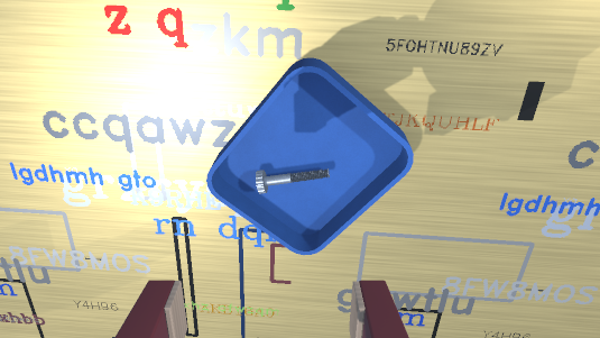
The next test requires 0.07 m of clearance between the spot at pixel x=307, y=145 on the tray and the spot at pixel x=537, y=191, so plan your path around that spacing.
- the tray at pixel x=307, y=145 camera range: 0.25 m
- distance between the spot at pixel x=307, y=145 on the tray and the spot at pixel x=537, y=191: 0.15 m
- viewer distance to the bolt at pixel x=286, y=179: 0.25 m
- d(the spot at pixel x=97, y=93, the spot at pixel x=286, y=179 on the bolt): 0.12 m
